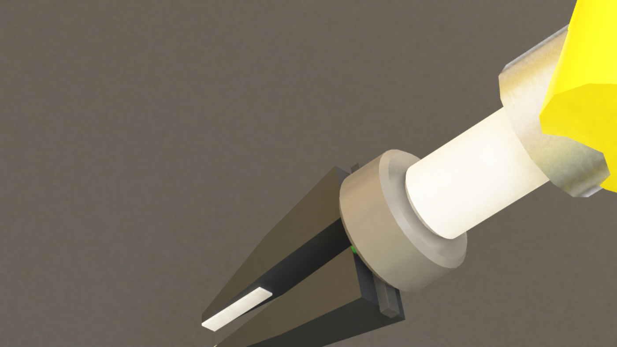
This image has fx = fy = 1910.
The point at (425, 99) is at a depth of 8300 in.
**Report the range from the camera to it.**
It looks closer to 48.2 in, so I'd double-check that 8300 in.

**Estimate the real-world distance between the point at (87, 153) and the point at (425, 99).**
About 8.6 in

